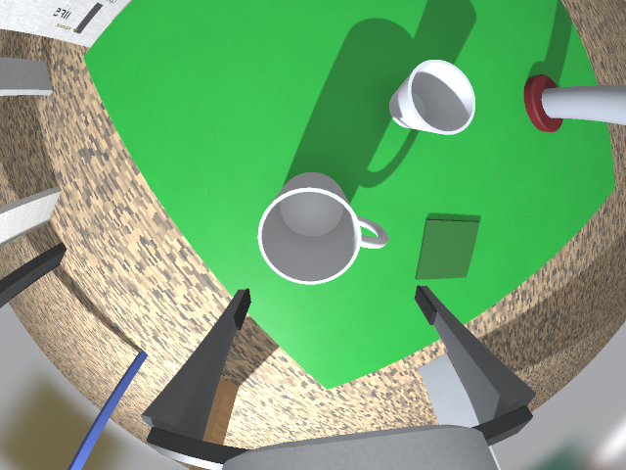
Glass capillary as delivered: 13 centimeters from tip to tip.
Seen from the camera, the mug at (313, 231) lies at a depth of 30.1 centimeters.
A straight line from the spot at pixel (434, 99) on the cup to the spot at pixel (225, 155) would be 24.8 centimeters long.
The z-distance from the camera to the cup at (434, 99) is 22 centimeters.
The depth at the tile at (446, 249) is 30.6 centimeters.
